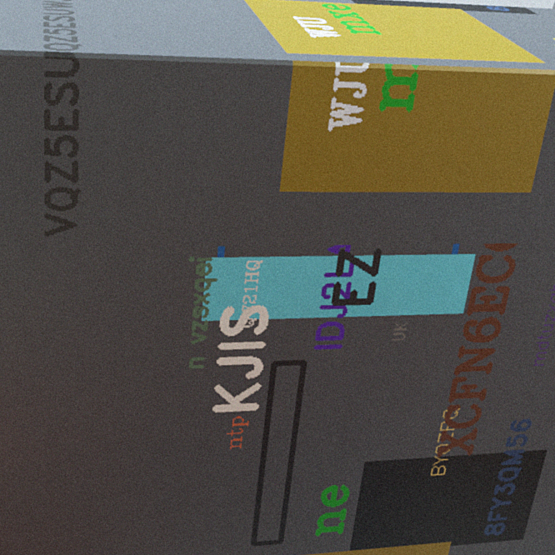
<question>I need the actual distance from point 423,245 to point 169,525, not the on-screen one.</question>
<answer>9.3 cm</answer>
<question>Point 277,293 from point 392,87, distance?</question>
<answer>5.2 cm</answer>
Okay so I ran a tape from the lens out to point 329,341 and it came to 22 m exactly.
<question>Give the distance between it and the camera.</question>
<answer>It looks closer to 22.4 cm, so I'd double-check that 22 m.</answer>
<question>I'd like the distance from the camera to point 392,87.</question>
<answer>19.7 cm</answer>
